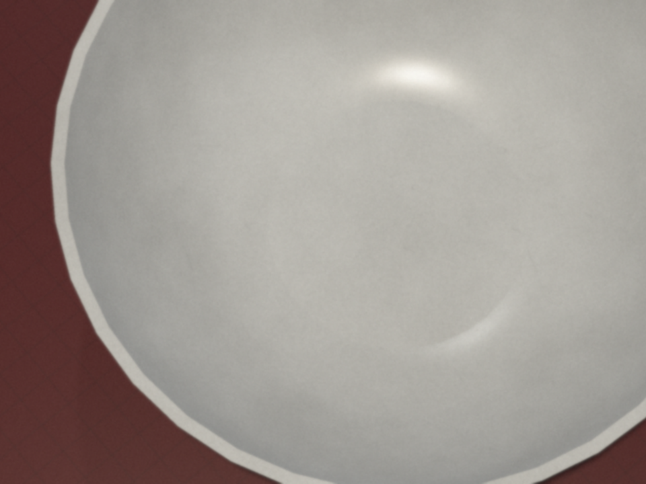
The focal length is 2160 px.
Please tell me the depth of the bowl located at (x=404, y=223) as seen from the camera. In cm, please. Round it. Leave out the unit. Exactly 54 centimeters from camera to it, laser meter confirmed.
54
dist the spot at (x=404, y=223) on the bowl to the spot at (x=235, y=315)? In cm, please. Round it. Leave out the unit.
5
